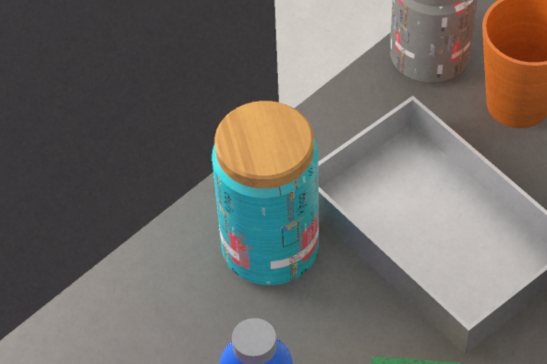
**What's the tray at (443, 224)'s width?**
About 0.13 m.

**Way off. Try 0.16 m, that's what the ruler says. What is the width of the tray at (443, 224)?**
0.16 m.

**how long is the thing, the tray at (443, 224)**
About 0.25 m.

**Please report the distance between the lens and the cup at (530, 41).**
About 1.58 m.

